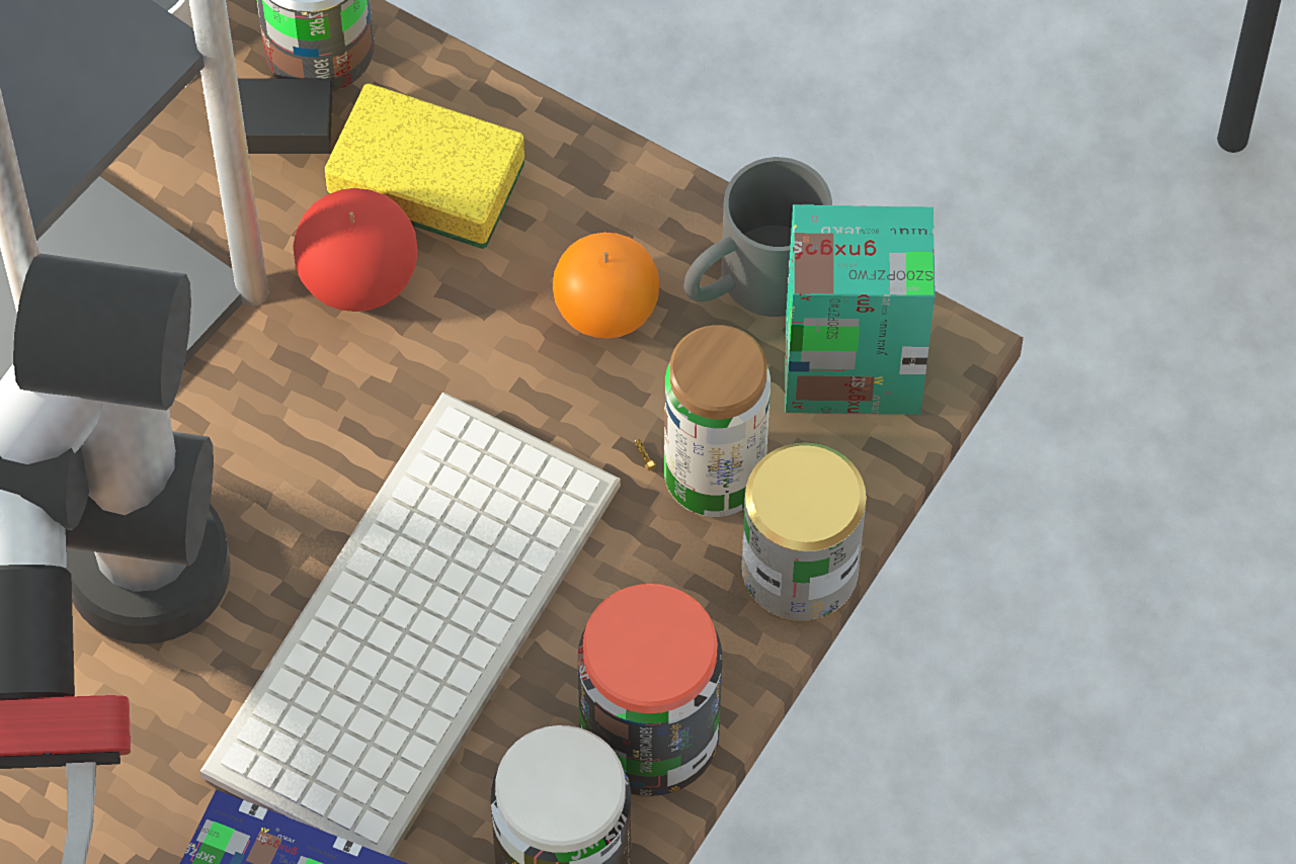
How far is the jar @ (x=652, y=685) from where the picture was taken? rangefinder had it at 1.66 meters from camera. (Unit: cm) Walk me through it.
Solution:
Depth = 166.0 cm (given)
There's nothing to calculate: the depth is 166.0 cm.
